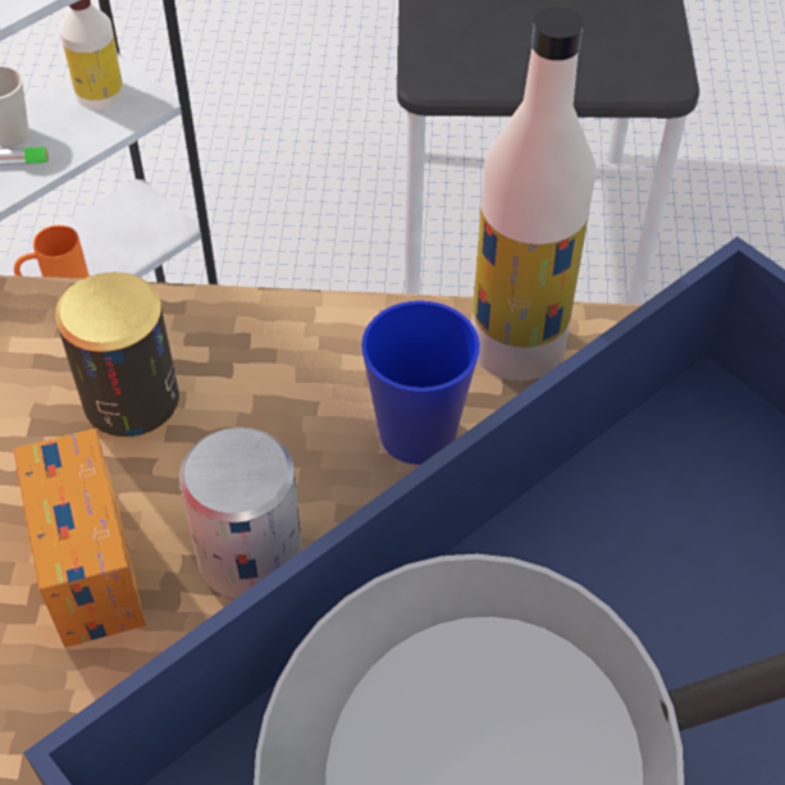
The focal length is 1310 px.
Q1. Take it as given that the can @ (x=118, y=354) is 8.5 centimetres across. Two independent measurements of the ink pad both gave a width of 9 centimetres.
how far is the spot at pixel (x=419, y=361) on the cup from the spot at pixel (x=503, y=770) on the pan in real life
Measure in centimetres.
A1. 41.7

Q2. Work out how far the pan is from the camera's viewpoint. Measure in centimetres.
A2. 89.6

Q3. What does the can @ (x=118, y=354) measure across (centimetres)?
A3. 8.5

